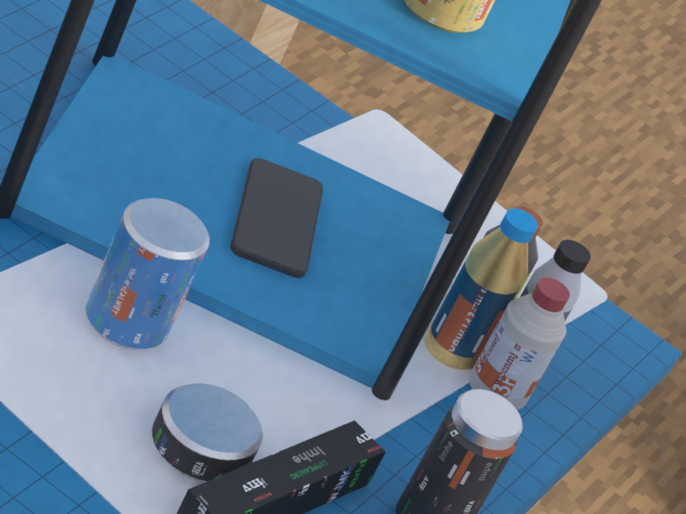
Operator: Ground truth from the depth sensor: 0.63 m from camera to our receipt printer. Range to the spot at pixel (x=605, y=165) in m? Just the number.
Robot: 4.05
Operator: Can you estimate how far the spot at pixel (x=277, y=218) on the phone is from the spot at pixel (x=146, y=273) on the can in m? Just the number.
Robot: 0.26
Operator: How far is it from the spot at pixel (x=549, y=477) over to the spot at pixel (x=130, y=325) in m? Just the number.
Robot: 0.39
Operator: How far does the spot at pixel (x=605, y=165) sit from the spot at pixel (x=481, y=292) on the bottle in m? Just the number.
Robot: 1.86
